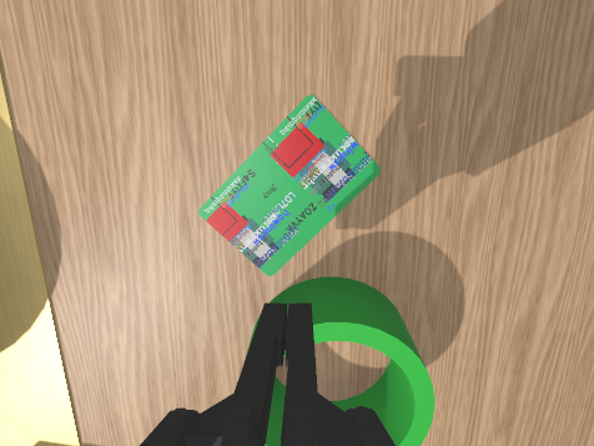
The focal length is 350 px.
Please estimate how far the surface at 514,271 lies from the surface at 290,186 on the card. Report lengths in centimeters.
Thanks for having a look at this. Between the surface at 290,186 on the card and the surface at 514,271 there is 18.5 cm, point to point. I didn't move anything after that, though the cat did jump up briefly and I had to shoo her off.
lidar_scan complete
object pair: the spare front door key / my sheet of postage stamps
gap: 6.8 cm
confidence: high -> 18.5 cm
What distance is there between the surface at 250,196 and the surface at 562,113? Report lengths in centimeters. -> ~22.4 cm
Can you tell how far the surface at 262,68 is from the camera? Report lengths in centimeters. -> ~23 cm
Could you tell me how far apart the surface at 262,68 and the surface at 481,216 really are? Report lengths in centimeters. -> ~18.6 cm
